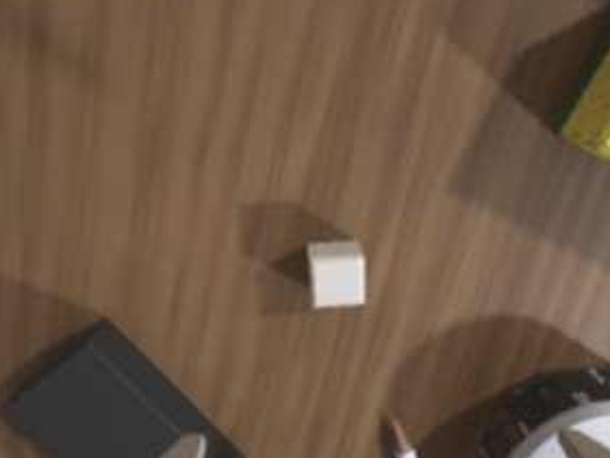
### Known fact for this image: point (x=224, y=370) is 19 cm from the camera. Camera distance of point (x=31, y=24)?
16 cm

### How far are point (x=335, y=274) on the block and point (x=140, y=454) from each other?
8.3 cm

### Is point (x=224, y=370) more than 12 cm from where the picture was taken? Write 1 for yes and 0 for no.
1

